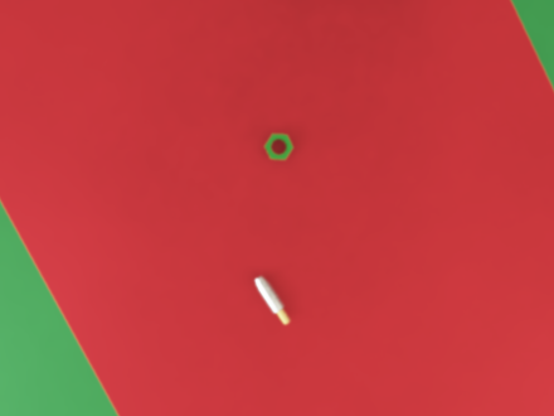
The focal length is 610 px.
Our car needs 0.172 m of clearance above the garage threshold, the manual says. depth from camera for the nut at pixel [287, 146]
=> In camera coordinates, the nut at pixel [287, 146] has a depth of 0.4 m.
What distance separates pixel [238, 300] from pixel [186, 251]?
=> The straight-line distance between pixel [238, 300] and pixel [186, 251] is 0.048 m.
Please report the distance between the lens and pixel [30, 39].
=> The camera is separated from pixel [30, 39] by 0.397 m.
